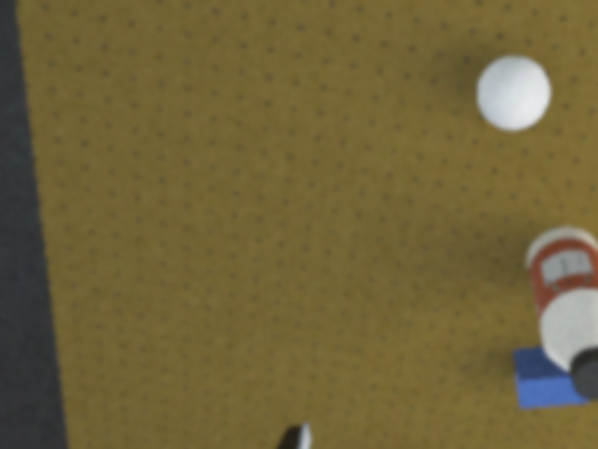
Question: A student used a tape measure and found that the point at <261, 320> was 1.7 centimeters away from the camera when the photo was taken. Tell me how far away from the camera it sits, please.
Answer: It looks closer to 54.8 centimeters, so I'd double-check that 1.7 centimeters.

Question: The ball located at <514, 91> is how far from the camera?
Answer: 38.5 centimeters

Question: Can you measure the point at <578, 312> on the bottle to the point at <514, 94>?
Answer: 13.3 centimeters

